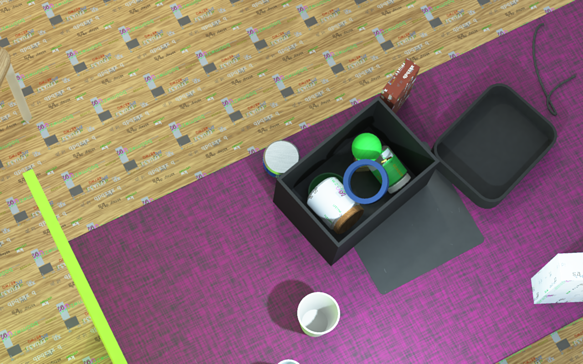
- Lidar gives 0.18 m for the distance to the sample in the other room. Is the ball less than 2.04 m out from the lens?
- No.
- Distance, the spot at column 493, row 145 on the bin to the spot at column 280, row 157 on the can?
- 0.51 m.
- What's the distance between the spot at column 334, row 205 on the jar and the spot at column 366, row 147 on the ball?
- 0.15 m.
